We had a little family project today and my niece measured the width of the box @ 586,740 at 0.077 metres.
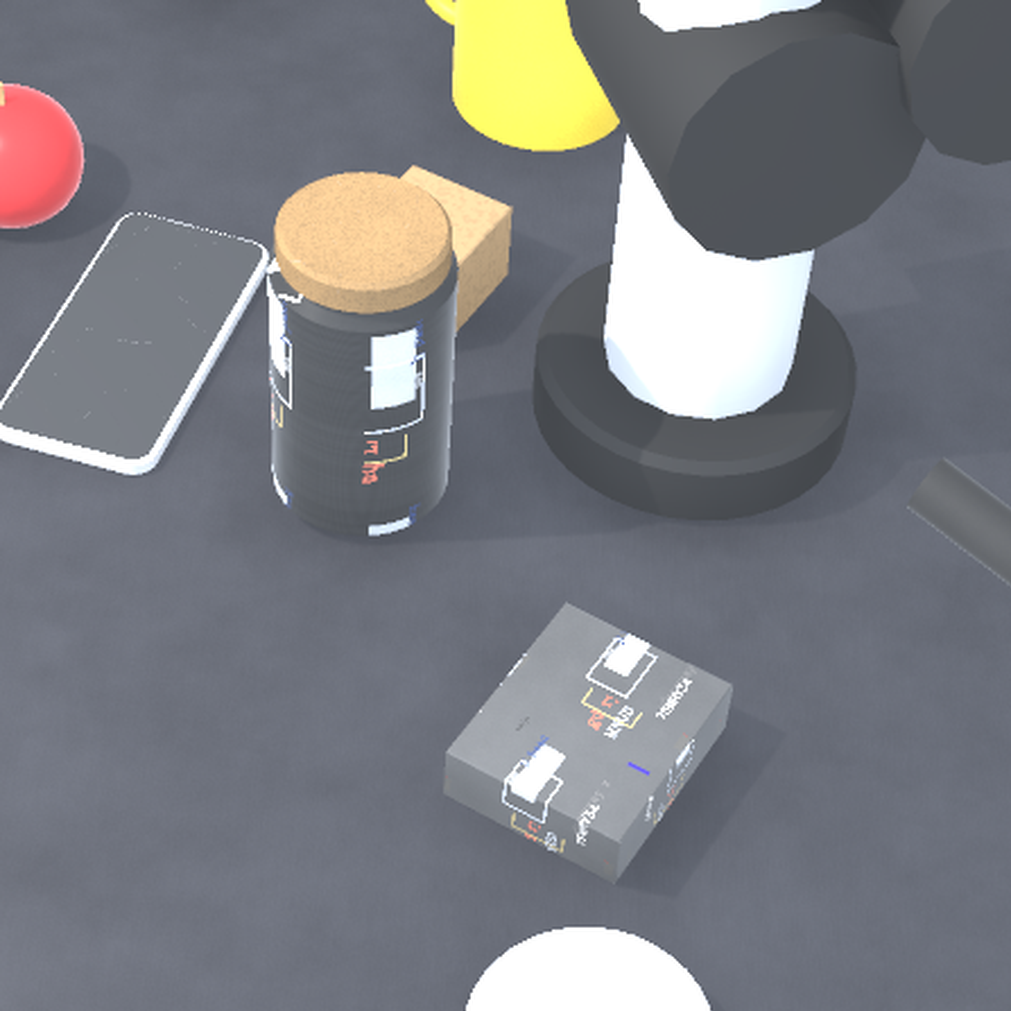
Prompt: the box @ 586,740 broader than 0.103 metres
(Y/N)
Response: N

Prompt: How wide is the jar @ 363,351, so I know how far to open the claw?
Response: 0.069 metres

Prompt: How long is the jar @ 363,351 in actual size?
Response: 0.146 metres

